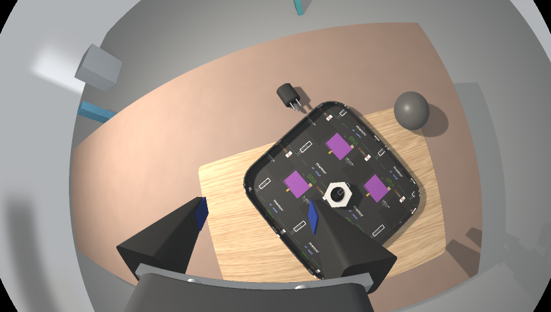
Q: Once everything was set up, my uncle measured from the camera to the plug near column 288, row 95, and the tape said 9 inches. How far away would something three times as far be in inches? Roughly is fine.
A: 27
